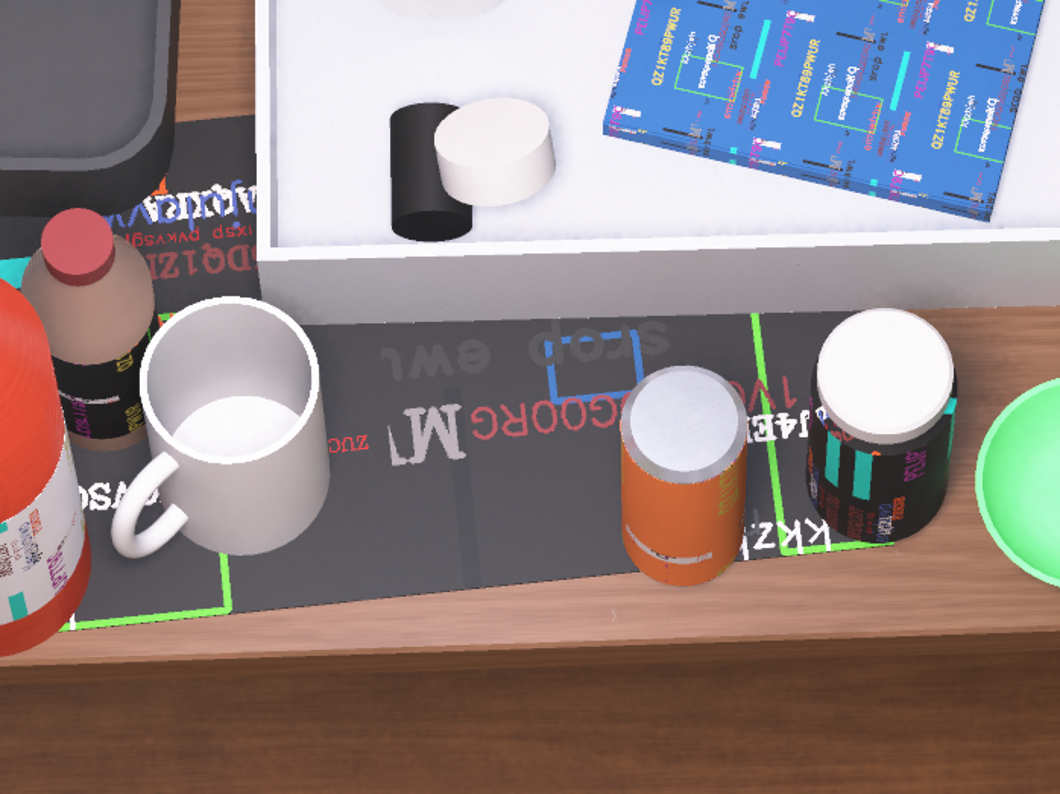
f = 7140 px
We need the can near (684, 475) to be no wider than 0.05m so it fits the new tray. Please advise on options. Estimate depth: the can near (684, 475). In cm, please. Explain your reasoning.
Physical size ≈ 5.2 cm
Opposite edges: (621, 475), (744, 475)
Size in pixels = 744 − 621 = 123 px
Distance from the camera = focal length × physical size / size in pixels = 7140 × 5.2 / 123 = 301.9 cm
